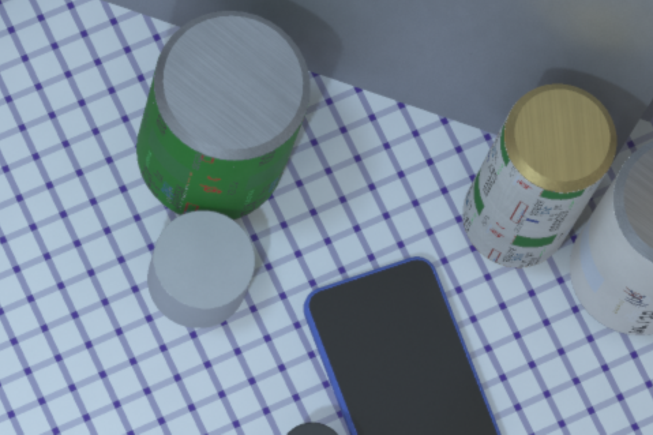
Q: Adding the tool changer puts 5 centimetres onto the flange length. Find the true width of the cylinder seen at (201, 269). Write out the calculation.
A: Depth ≈ 195.5 cm
Edge pixels: (152, 253), (248, 285)
Size in the image = √((248 − 152)² + (285 − 253)²) = 101 px
Focal length ≈ 4080 px
Actual size = depth × size in the image ÷ focal length = 195.5 × 101 ÷ 4080 = 4.8 cm
